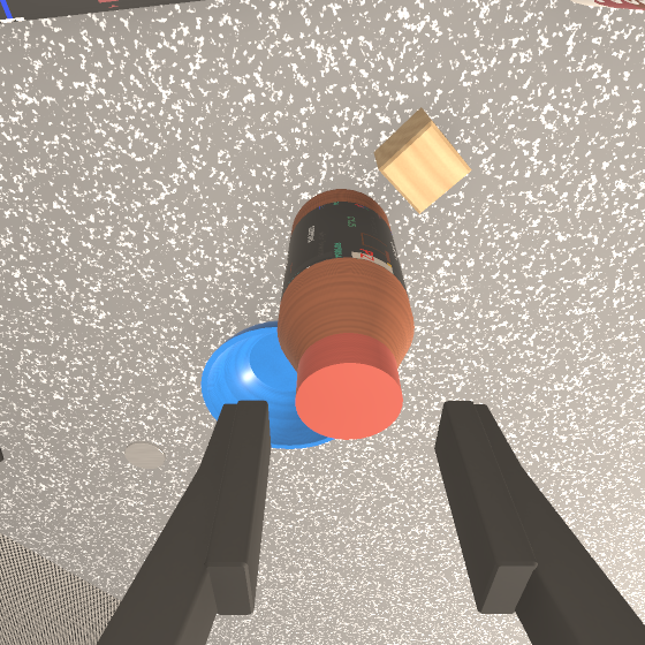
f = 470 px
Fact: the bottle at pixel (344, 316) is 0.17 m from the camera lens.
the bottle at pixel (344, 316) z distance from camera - 0.17 m
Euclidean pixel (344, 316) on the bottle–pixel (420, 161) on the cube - 0.091 m
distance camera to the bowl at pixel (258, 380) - 0.327 m
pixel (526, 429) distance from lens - 0.361 m
